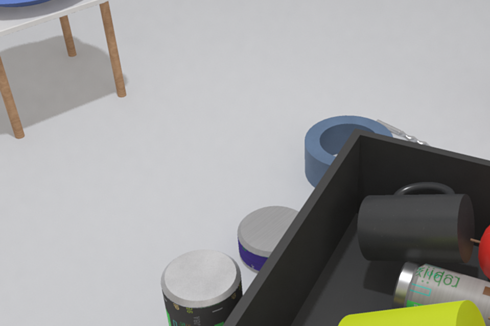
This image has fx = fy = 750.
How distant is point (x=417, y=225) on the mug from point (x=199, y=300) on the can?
23 centimetres
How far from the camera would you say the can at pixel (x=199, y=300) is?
67 centimetres
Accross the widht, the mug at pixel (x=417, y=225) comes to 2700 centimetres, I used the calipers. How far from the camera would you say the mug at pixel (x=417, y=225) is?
76 centimetres
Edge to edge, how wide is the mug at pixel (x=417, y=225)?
2700 centimetres can't be right. It looks like about 12 centimetres.
